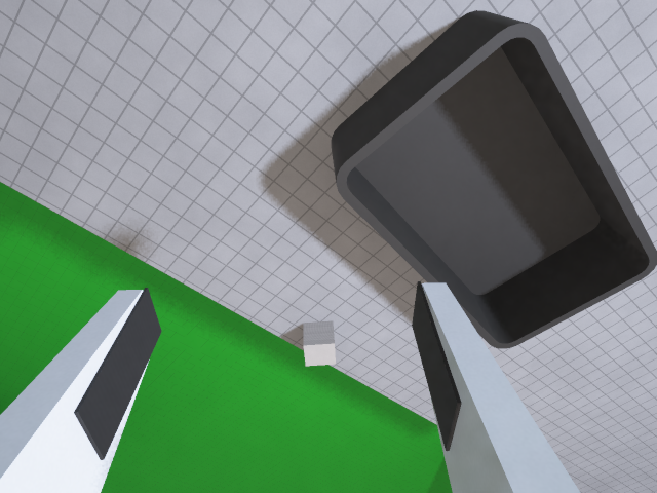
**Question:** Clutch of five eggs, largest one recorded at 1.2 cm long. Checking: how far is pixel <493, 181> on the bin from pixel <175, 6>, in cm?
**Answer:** 24 cm

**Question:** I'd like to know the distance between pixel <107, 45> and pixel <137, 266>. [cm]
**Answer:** 131 cm

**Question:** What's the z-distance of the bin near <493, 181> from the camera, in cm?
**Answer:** 31 cm

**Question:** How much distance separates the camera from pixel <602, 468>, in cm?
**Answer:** 58 cm

